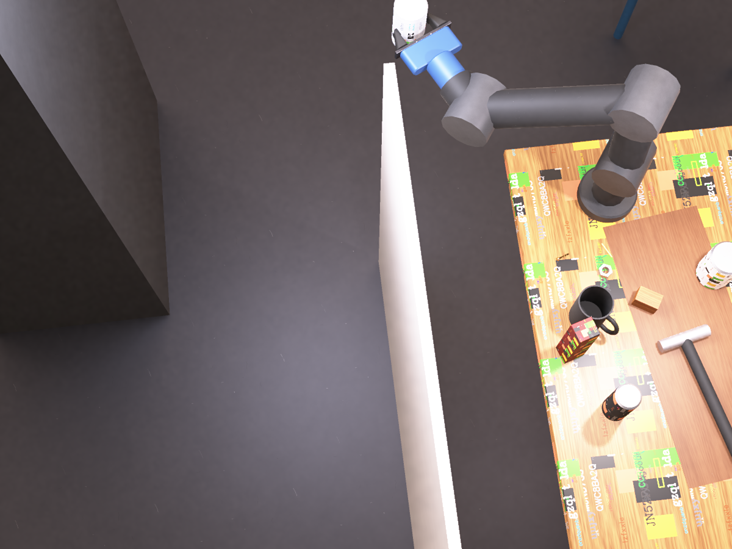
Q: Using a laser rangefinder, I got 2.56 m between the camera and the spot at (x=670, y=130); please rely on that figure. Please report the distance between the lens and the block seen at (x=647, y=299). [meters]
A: Around 1.8 m
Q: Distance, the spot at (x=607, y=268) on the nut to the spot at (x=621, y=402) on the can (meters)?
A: Around 0.27 m
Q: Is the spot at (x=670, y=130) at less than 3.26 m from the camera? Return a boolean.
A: True
